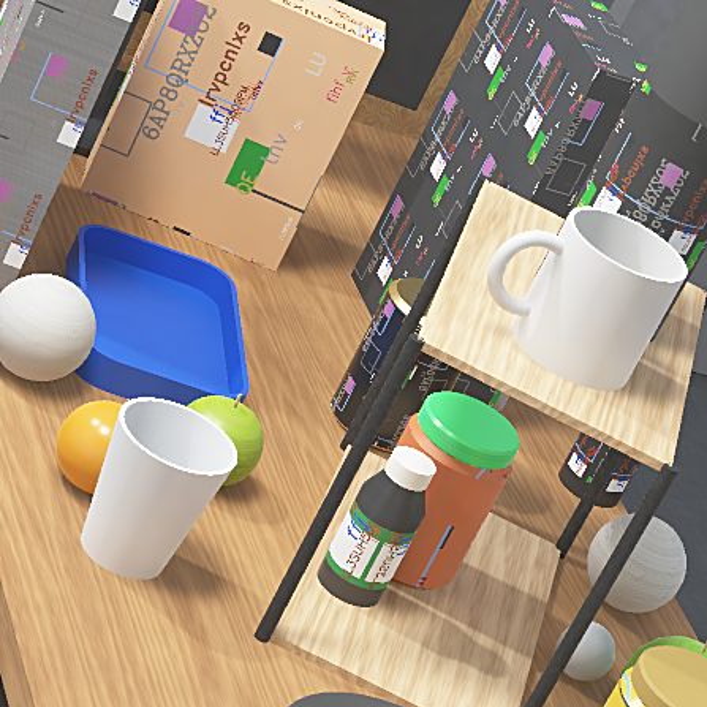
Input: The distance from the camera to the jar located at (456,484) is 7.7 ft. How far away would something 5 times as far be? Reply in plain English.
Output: That comes to 38.5 ft.
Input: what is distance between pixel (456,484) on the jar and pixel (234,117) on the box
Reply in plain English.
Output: Straight line: 1.8 ft.
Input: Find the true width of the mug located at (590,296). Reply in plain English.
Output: 0.4 ft wide.
